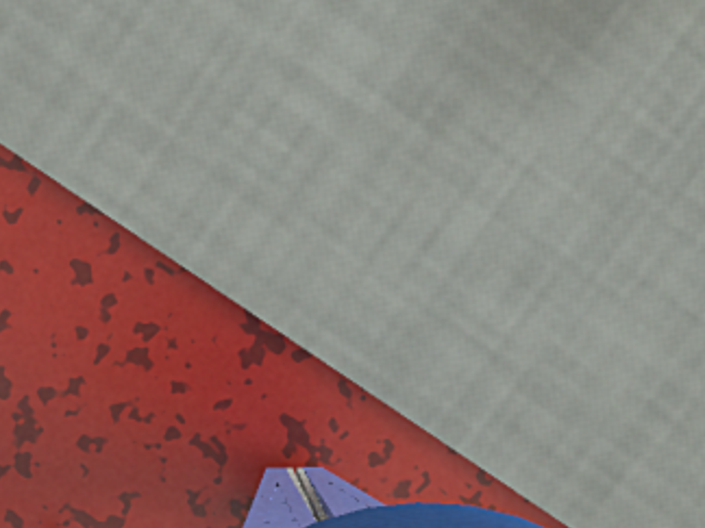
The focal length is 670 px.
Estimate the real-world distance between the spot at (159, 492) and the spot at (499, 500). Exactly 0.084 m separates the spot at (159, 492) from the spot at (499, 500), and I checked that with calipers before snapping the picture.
0.084 m
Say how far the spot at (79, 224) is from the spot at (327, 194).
0.058 m
